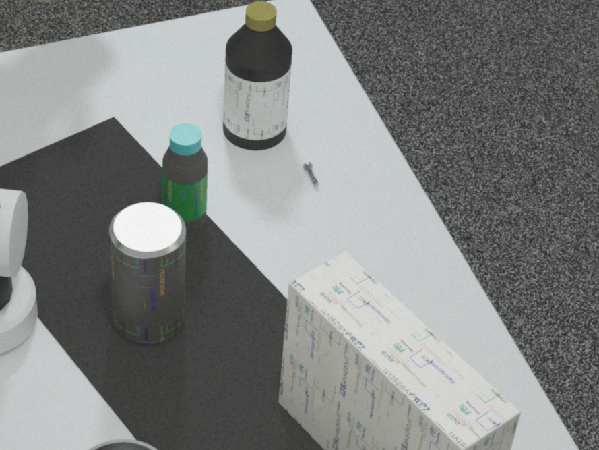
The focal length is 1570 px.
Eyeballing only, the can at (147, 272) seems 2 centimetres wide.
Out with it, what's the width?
6 centimetres.
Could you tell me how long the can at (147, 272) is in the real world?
13 centimetres.
